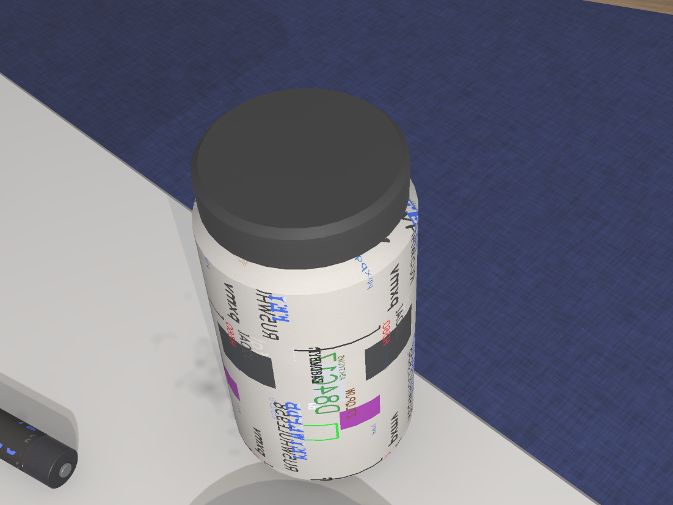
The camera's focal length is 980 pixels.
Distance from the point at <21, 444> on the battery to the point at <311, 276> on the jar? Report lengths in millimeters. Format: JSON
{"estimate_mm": 137}
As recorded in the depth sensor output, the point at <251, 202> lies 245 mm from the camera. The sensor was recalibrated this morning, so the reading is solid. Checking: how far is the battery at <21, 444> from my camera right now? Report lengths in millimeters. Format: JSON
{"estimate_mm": 327}
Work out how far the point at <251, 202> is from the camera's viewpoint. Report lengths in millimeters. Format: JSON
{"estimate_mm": 245}
